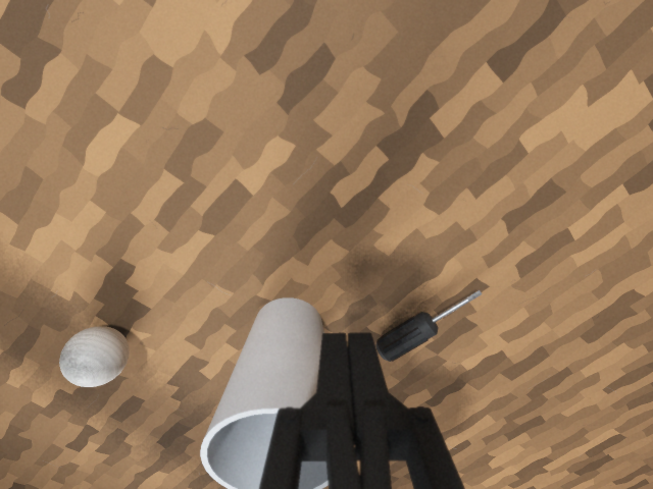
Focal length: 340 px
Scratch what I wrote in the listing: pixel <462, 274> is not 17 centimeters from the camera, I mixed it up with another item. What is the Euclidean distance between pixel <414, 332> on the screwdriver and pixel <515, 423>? 17 centimeters or so.
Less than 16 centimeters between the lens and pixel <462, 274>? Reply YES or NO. NO
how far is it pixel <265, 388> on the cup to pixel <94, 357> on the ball approx 13 centimeters
